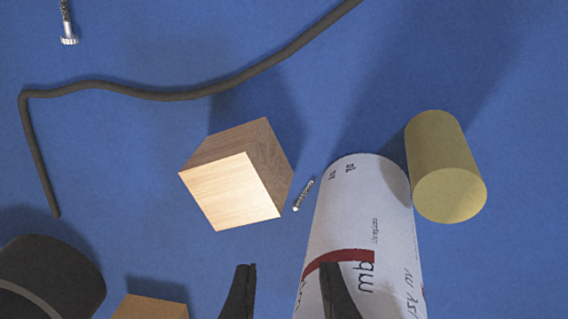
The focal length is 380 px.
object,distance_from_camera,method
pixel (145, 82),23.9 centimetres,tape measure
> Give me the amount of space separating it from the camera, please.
23.9 centimetres.
